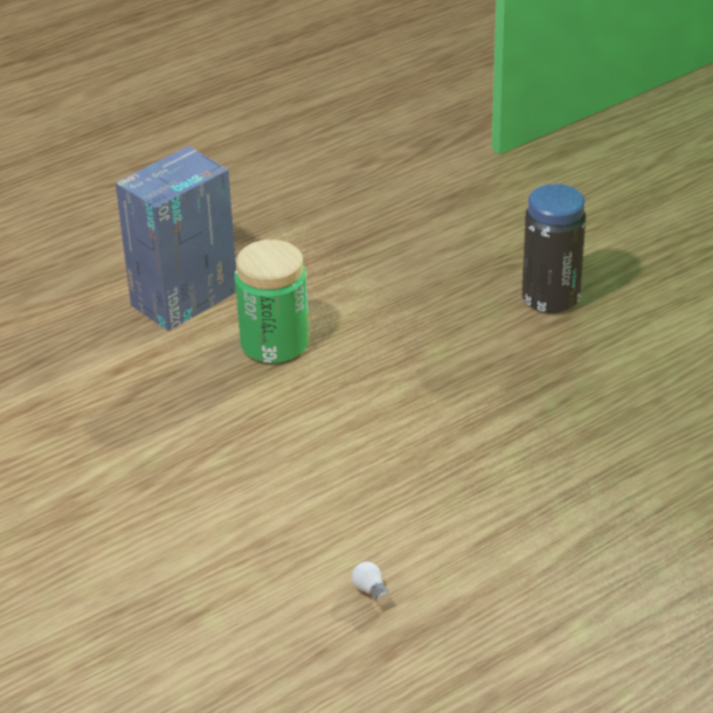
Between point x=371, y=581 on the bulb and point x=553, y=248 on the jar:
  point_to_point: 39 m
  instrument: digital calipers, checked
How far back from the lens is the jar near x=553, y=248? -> It's roughly 1.77 m from the lens.
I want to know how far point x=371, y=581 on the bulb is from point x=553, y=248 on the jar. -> I think there's been a mix-up: it looks like 0.43 m, not 39 m.
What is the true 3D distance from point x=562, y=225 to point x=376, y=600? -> Close to 0.45 m.
